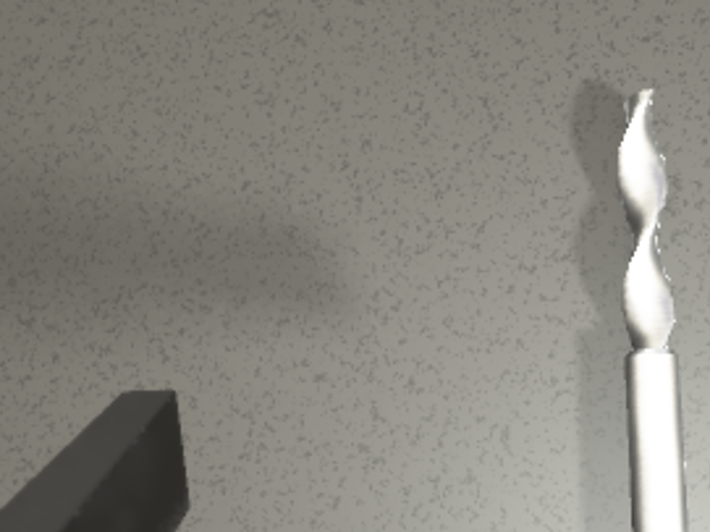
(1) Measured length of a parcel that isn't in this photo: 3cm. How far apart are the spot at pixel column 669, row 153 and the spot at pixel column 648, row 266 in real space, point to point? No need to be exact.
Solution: About 3cm
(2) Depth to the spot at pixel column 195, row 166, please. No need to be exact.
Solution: About 26cm
